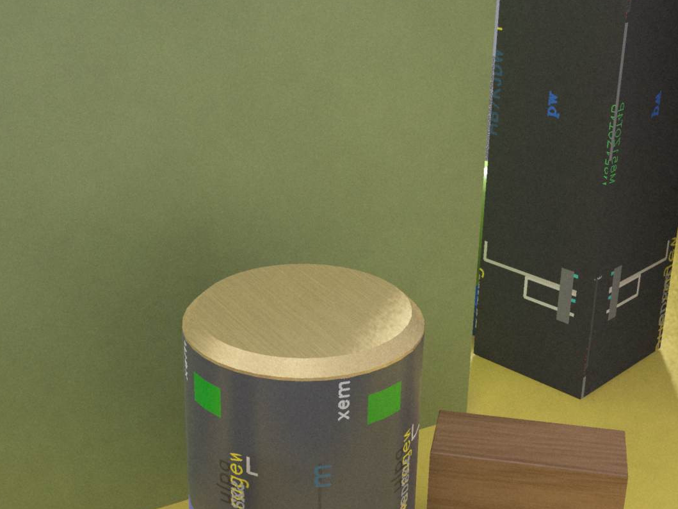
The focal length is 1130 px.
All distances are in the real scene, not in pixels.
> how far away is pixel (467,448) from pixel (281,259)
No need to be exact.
0.1 m.
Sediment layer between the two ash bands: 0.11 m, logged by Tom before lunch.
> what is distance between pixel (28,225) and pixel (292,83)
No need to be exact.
0.1 m.
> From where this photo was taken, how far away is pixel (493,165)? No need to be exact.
0.51 m.
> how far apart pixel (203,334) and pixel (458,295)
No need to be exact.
0.17 m.
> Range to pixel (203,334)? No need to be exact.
0.33 m.
